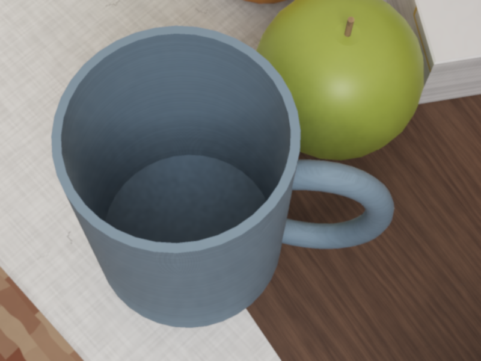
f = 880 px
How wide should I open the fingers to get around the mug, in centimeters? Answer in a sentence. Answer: The width across the mug works out to 7.7 cm.
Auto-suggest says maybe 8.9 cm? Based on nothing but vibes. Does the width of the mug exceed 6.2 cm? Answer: yes
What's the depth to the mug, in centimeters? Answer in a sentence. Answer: The distance from the camera to the mug is 37.5 cm.
